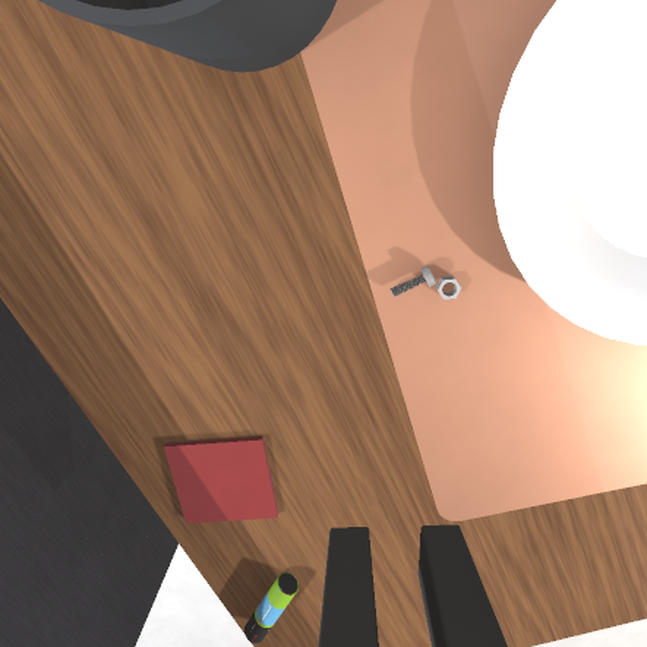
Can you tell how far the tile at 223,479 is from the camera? 272 mm from the camera.
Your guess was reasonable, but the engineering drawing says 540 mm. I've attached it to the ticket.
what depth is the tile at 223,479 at 540 mm.
